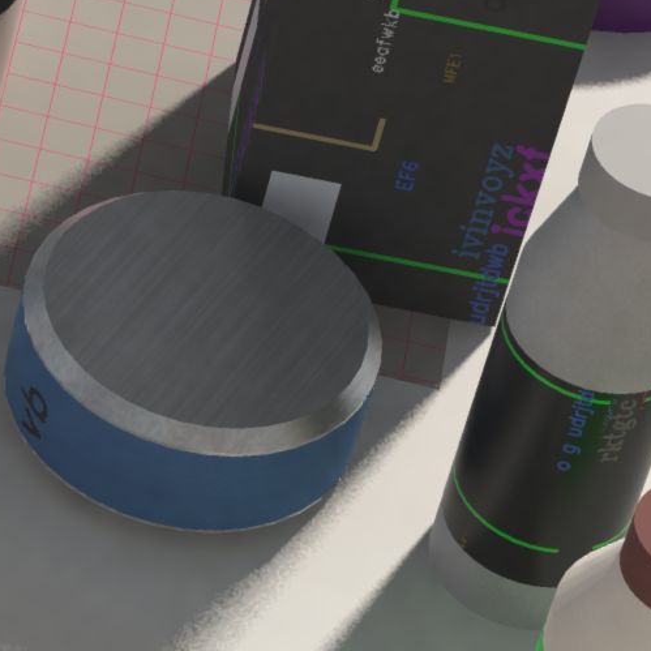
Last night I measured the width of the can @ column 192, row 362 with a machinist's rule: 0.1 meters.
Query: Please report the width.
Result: 0.1 meters
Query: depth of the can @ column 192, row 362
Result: 1.53 meters
